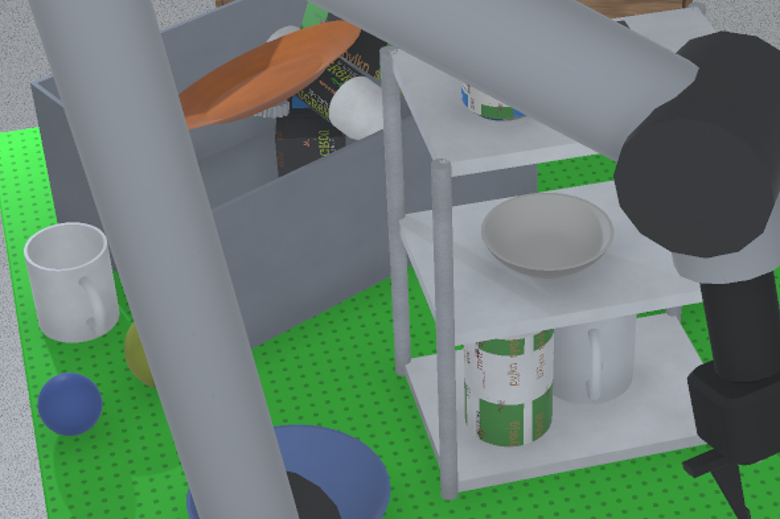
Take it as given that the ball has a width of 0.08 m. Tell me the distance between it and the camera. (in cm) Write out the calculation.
Physical size = 8.0 cm (as stated)
Opposite edges: (37, 404), (101, 404)
Size in pixels = 101 − 37 = 64 px
Focal length ≈ 1820 px
Depth = focal length × physical size / size in pixels = 1820 × 8.0 / 64 = 227.5 cm
